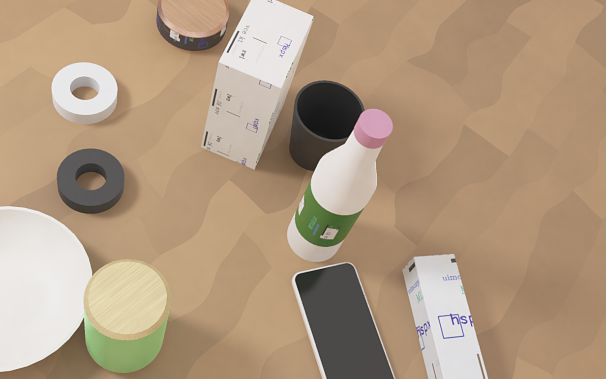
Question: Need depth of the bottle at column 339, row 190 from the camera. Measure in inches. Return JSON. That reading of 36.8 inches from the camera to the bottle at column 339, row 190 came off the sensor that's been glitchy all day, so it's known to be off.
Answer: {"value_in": 28.7}

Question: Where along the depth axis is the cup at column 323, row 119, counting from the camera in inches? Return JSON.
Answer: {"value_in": 36.1}

